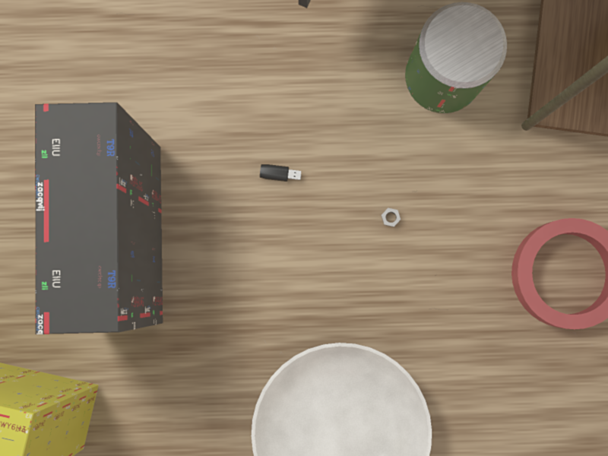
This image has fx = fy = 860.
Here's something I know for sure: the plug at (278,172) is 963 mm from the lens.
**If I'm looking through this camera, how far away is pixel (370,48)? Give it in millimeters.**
roughly 987 mm

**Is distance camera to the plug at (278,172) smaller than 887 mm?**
no

